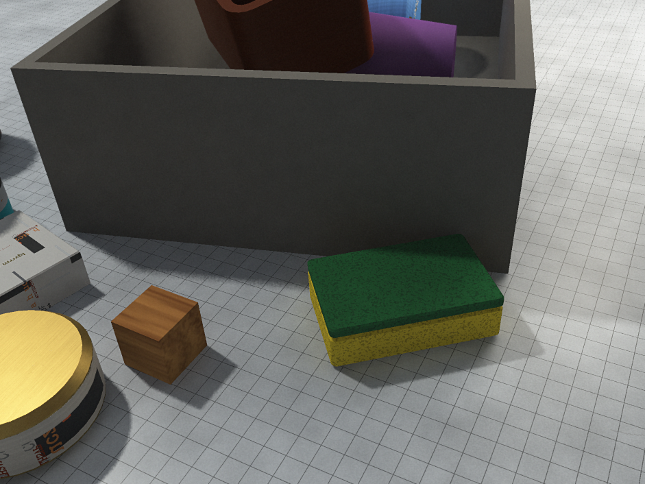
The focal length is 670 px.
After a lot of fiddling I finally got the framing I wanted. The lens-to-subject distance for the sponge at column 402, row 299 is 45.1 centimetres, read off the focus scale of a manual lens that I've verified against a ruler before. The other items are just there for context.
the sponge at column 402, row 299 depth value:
45.1 centimetres
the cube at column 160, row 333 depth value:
42.8 centimetres
